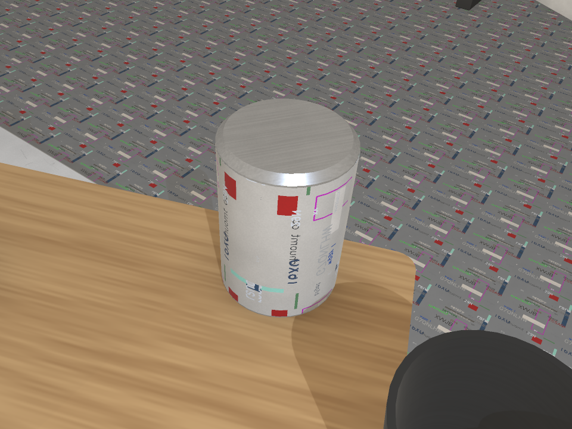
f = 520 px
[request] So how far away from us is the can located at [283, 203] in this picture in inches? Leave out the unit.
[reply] 9.7
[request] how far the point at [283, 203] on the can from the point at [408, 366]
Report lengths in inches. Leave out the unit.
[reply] 3.8
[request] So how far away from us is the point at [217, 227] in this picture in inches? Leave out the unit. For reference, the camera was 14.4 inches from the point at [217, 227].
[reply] 14.4
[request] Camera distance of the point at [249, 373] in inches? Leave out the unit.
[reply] 11.2
